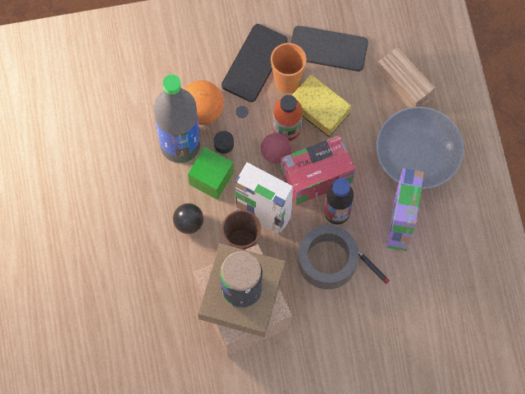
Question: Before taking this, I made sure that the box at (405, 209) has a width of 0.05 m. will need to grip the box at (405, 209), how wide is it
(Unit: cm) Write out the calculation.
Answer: True size ≈ 5.0 cm (as stated)
No estimate is needed, so the answer is 5.0 cm.
